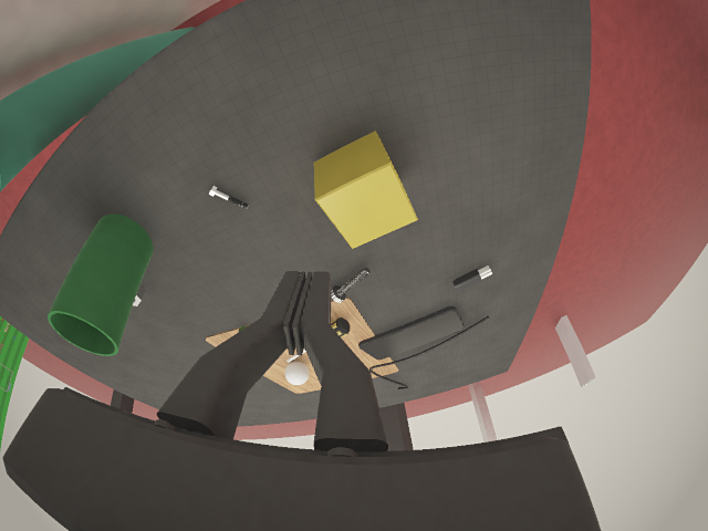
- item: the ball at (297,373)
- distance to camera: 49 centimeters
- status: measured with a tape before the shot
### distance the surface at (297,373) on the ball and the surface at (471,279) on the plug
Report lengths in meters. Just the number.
0.33

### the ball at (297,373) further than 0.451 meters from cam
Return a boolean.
True

